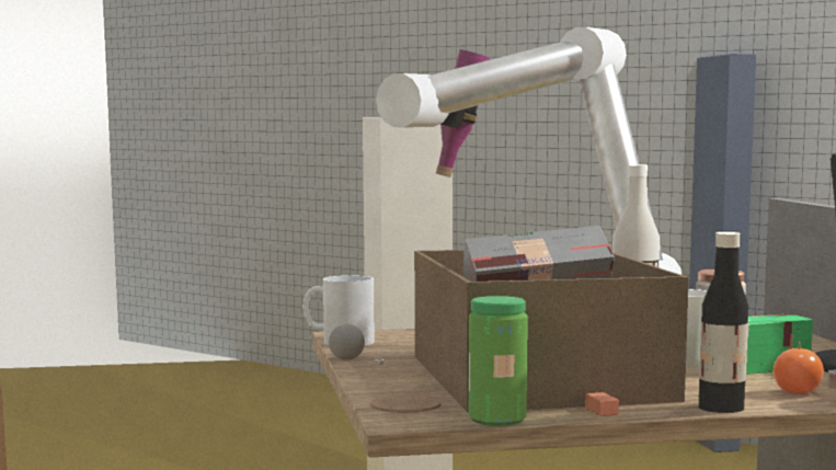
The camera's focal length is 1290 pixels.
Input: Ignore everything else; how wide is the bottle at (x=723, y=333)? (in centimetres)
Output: I'd say 6 centimeters.
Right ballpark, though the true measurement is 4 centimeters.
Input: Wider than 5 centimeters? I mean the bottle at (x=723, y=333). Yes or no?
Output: no
